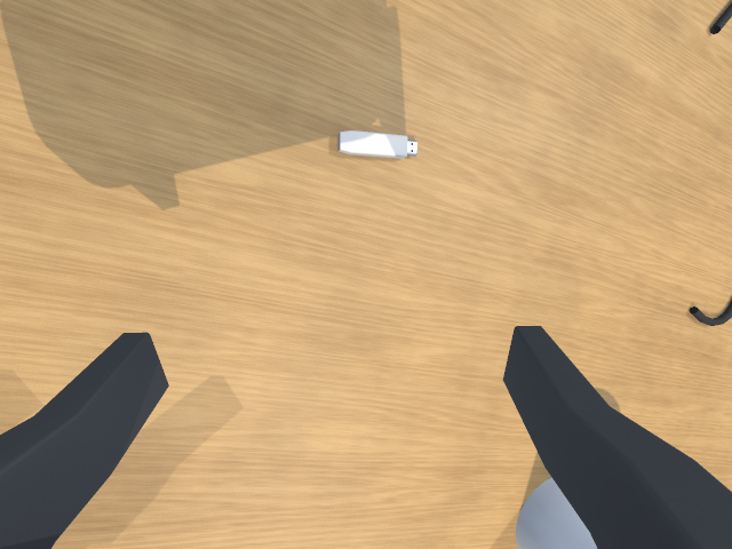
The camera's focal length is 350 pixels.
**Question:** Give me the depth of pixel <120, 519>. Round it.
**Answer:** 0.18 m

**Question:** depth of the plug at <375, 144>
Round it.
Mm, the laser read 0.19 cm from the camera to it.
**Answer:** I think there's been a mix-up: it looks like 0.19 m, not 0.19 cm.

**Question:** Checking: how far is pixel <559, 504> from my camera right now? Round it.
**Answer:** 0.25 m

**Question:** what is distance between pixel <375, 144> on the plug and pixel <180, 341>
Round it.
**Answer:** 0.14 m

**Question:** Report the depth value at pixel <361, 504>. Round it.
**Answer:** 0.22 m

